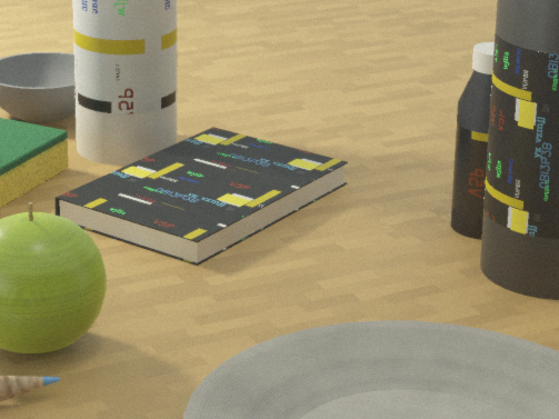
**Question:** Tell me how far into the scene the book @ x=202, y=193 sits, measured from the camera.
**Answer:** I'd say 44 inches.

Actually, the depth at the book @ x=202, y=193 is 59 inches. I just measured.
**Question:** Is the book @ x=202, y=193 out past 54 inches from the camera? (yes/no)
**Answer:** yes

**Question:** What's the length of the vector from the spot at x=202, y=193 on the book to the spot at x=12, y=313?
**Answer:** 13 inches

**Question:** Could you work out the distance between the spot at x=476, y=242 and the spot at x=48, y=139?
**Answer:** 16 inches

